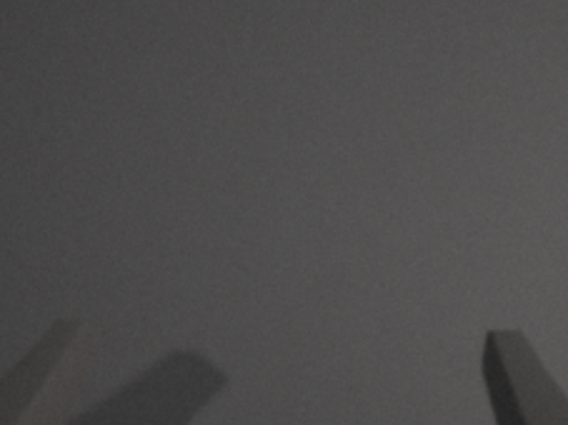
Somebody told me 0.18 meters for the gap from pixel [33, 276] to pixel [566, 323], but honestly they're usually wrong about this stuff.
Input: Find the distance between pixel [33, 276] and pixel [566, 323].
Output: approx. 0.161 meters
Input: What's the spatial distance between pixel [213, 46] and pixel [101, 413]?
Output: approx. 0.13 meters
